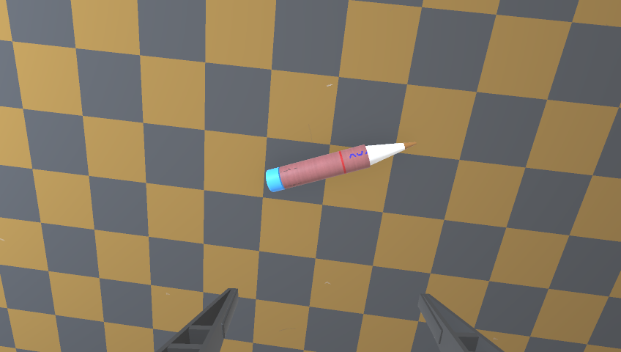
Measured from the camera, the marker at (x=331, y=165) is 0.19 meters away.
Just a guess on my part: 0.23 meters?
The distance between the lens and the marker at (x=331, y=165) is 0.19 meters.
